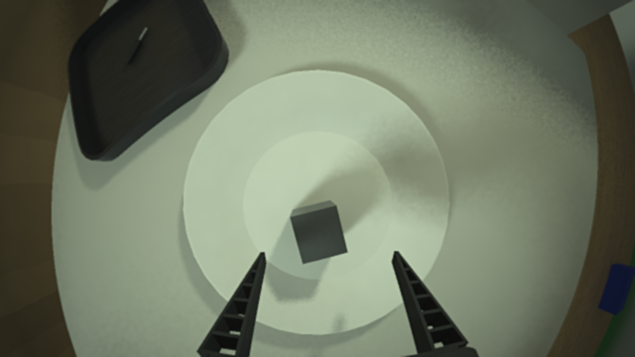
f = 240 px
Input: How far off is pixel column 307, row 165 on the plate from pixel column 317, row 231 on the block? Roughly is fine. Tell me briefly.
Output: Approximately 0.07 metres.
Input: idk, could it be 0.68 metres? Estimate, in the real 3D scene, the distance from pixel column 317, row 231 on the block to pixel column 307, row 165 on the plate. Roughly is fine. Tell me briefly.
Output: Straight line: 0.07 metres.
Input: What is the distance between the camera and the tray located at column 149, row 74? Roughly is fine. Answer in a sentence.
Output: The depth is 0.21 metres.
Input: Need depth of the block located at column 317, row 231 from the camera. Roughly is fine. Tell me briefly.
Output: 0.18 metres from the camera.
